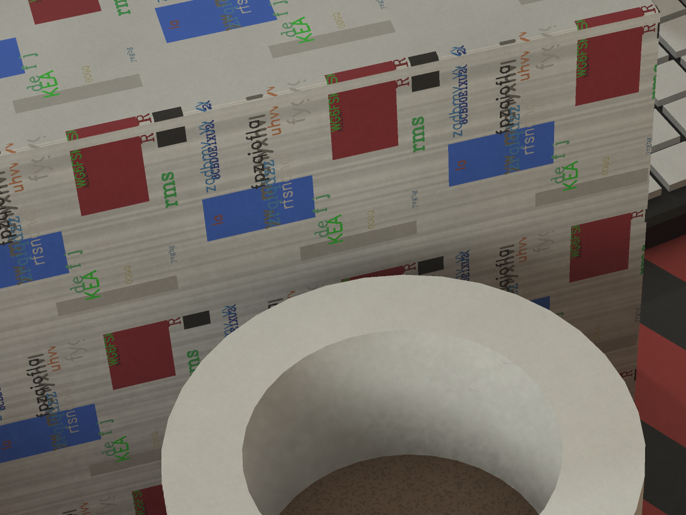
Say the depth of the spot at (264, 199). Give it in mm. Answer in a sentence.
I'd estimate 557mm.
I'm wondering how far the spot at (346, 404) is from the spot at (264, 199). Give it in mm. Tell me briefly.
~57mm
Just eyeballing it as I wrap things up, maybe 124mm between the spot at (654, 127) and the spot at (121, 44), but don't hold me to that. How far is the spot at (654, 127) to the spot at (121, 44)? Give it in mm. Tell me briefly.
Around 254mm, point to point.
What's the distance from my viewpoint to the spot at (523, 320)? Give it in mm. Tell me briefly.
Somewhere near 550mm.
